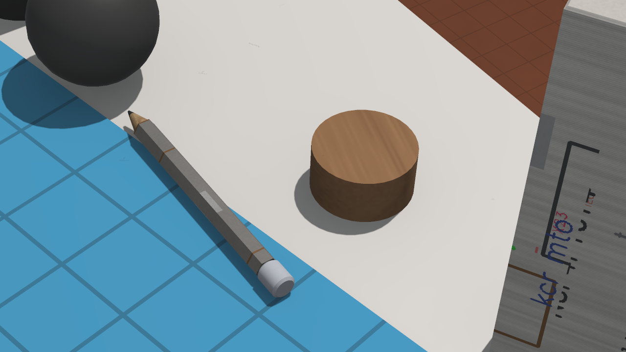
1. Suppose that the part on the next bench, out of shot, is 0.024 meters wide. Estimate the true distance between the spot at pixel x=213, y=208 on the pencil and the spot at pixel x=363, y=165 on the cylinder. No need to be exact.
Approximately 0.06 meters.
